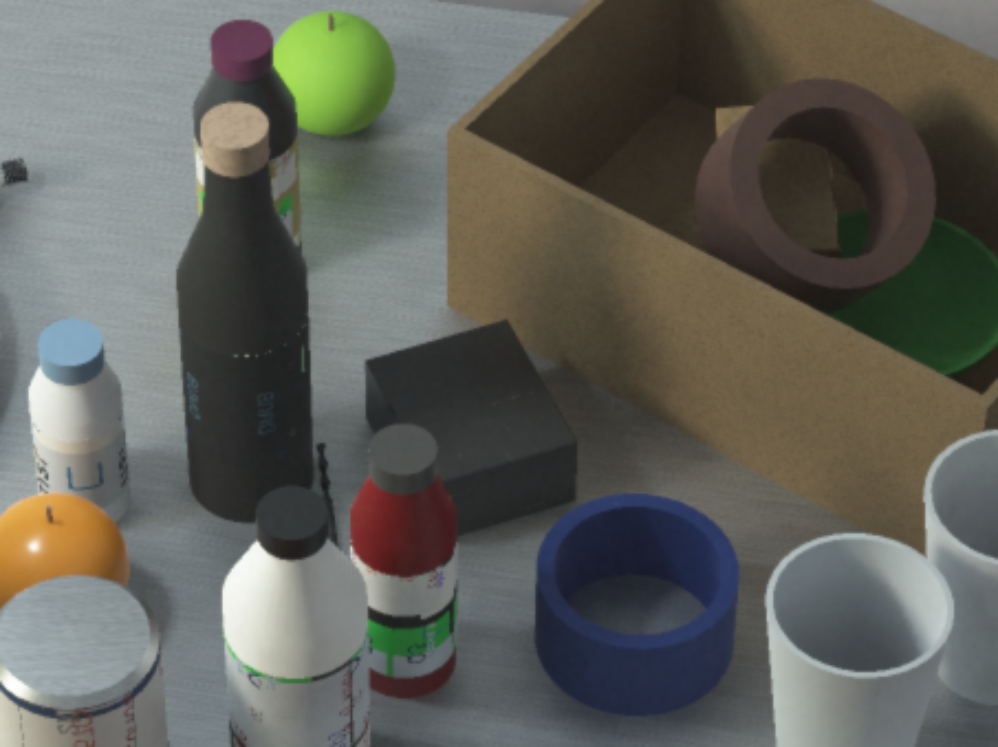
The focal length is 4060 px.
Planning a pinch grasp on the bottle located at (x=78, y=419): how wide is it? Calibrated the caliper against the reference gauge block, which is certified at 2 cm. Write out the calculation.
Depth: about 187.4 cm
Opposite edges: (31, 426), (121, 417)
Size in pixels = sqrt((121 - 31)^2 + (426 - 417)^2) = 90 px
Real size = depth * size in pixels / focal length = 187.4 * 90 / 4060 = 4.2 cm
